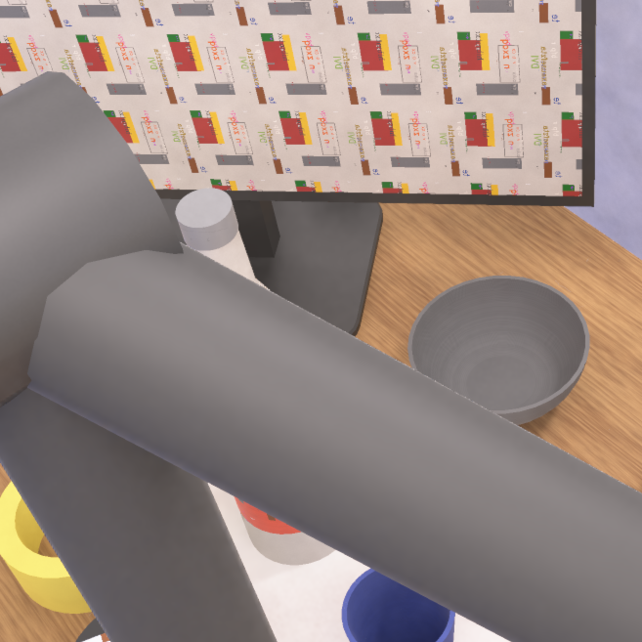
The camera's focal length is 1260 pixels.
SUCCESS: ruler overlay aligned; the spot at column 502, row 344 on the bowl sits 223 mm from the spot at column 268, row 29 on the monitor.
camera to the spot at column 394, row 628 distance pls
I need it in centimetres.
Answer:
60 cm.
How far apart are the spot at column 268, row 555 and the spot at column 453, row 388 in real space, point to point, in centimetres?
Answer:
14.3 cm.
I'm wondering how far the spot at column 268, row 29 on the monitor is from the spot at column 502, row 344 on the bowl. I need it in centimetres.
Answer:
22.3 cm.
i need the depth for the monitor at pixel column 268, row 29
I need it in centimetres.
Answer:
65.9 cm.
